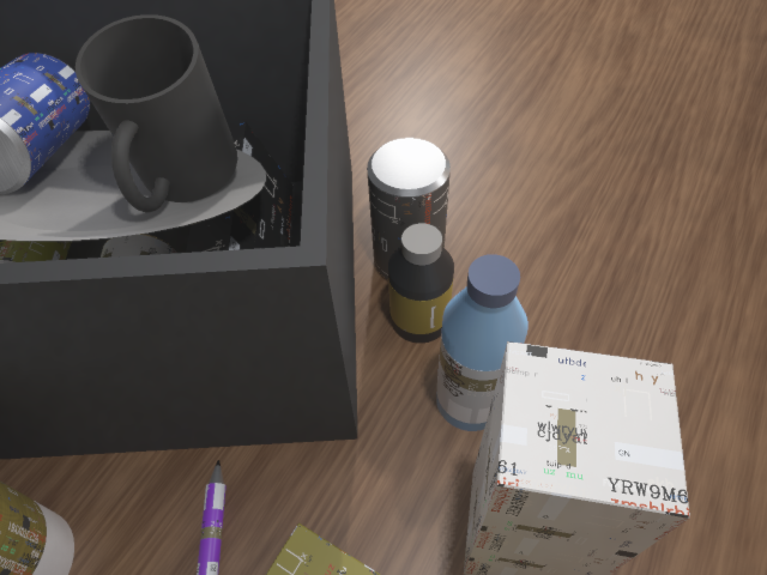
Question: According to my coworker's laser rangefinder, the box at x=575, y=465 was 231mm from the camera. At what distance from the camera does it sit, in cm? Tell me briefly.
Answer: Using the given value, 23.1 cm.

